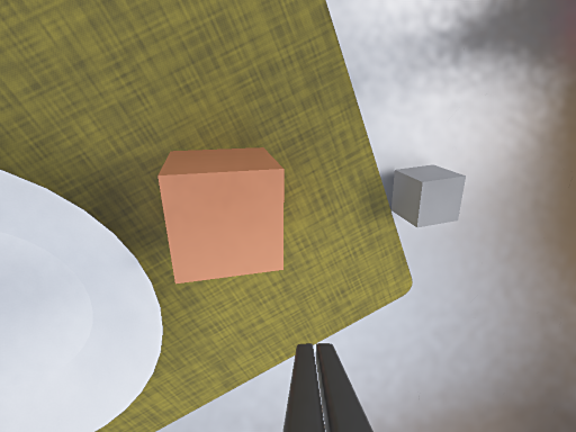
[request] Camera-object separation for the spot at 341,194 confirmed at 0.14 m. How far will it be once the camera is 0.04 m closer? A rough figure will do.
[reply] 0.1 m.
